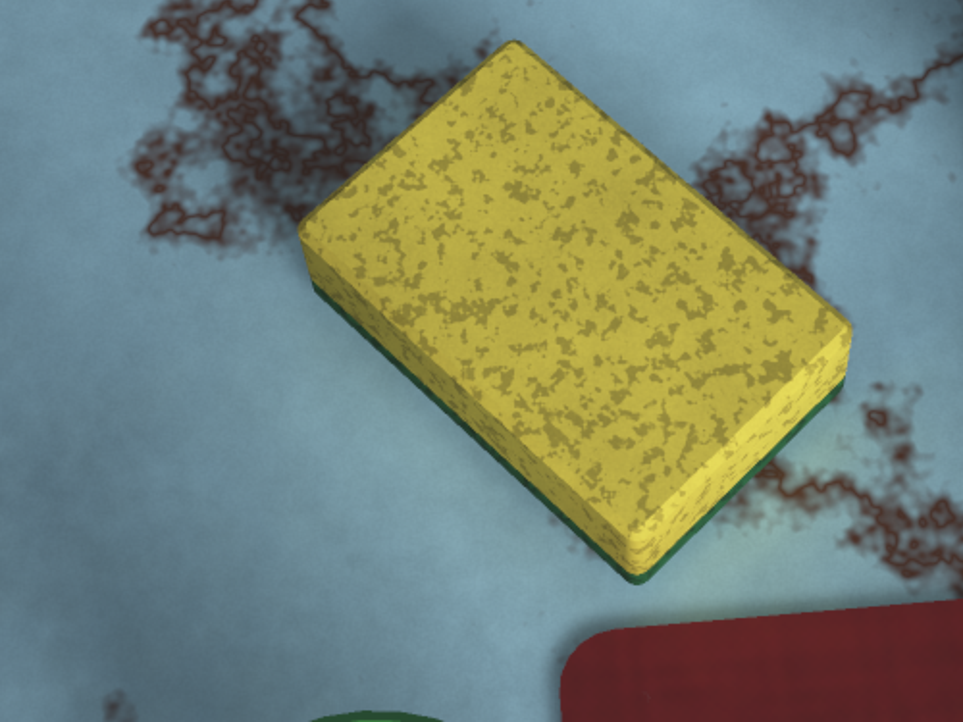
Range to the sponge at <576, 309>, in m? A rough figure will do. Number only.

0.56

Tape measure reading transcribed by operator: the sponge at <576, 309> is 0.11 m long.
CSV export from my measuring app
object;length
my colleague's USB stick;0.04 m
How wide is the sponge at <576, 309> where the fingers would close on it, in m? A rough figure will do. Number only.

0.07

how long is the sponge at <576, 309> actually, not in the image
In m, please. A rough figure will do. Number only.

0.11

